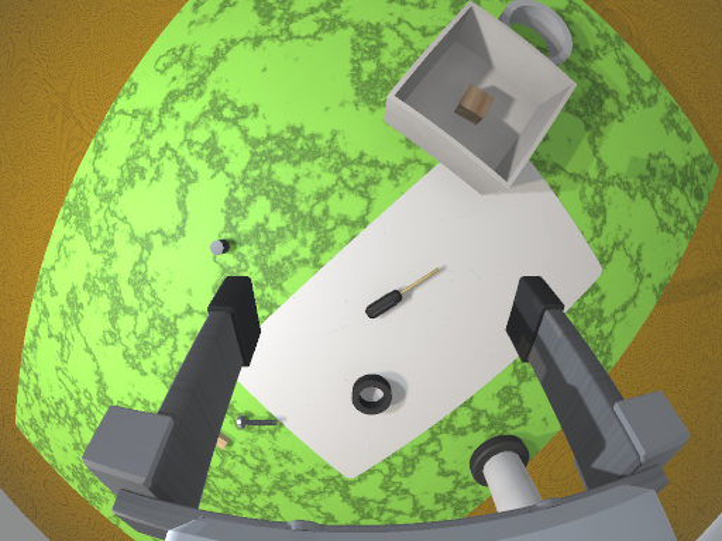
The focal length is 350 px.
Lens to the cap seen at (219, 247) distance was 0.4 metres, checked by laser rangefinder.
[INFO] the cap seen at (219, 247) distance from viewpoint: 0.4 metres.
